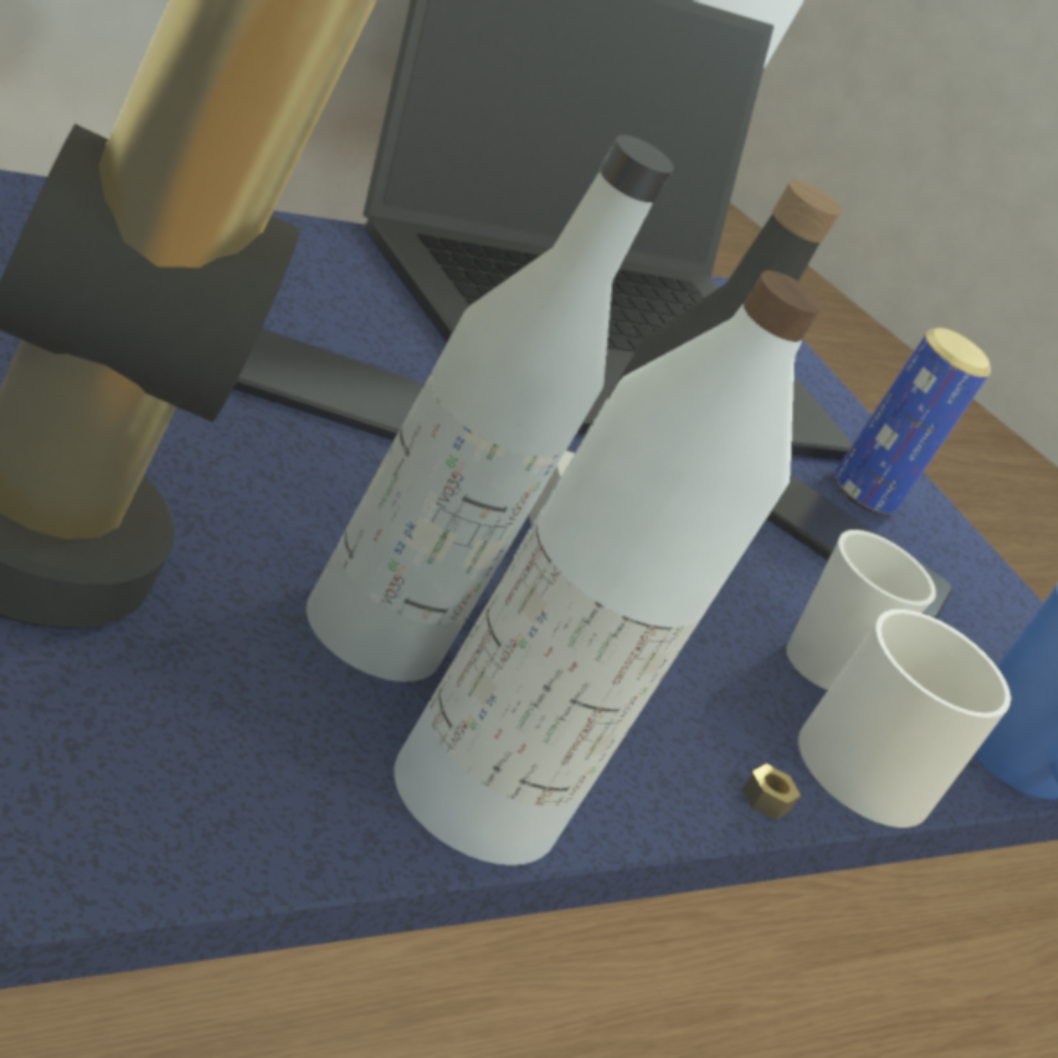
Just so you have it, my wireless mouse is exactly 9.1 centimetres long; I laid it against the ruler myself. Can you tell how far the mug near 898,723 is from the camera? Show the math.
Physical size: about 12.5 cm
Edges: (840, 800), (963, 636)
Size in pixels = sqrt((963 - 840)^2 + (800 - 636)^2) = 205 px
Focal length: about 2220 px
Depth = focal length * physical size / size in pixels = 2220 * 12.5 / 205 = 135.4 cm
